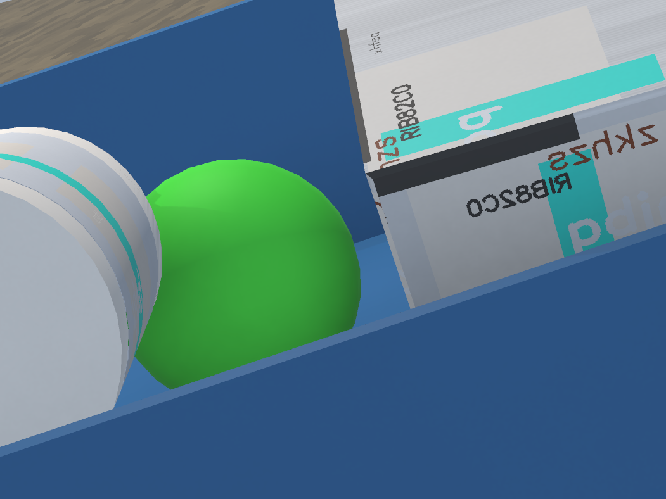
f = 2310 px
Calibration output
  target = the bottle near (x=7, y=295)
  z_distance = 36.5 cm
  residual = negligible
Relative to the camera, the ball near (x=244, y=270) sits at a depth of 49.7 cm.
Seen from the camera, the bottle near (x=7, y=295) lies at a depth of 36.5 cm.
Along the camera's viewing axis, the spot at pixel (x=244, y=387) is 32.3 cm out.
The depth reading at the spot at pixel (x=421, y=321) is 32.2 cm.
